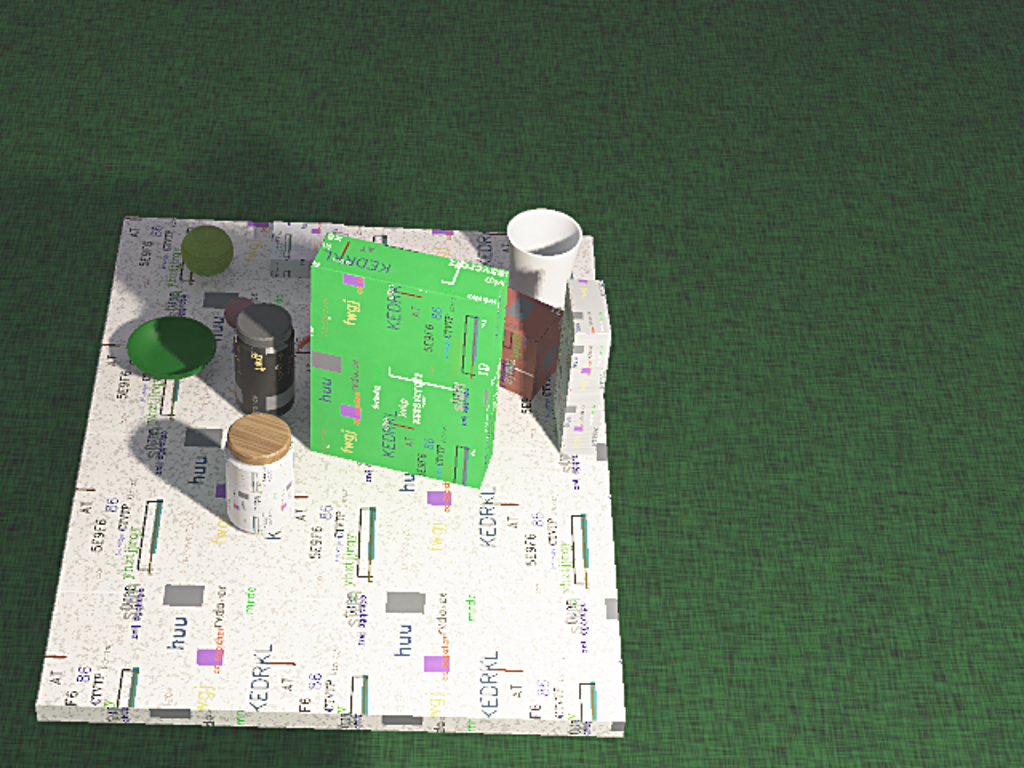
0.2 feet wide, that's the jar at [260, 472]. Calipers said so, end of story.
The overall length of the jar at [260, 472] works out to 0.4 feet.
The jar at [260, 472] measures 0.2 feet across.
